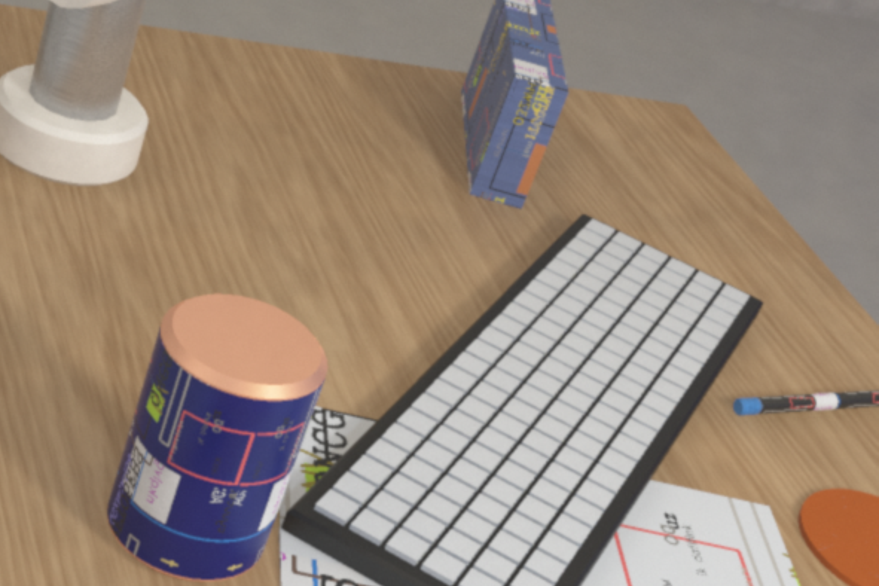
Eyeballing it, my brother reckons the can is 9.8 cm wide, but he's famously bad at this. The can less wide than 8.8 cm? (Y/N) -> Y
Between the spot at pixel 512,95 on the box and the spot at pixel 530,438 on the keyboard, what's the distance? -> About 30.3 cm.
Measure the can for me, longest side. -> Around 12.6 cm, longest side.
